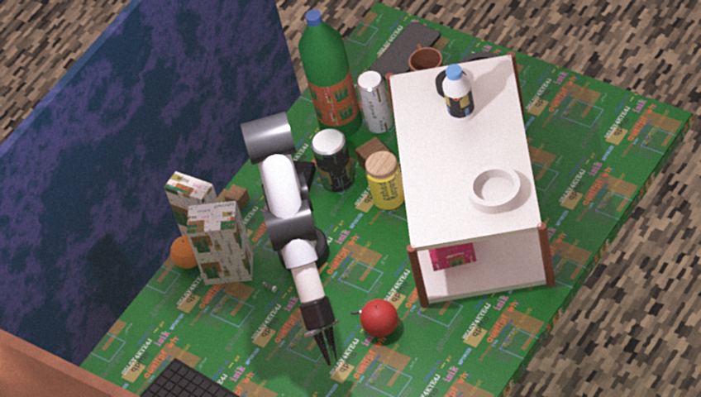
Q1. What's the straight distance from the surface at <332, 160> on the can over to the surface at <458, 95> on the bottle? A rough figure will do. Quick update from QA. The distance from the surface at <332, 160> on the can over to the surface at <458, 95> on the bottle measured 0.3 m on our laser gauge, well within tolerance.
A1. 0.3 m.

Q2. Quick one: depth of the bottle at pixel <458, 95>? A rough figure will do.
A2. 3.9 m.

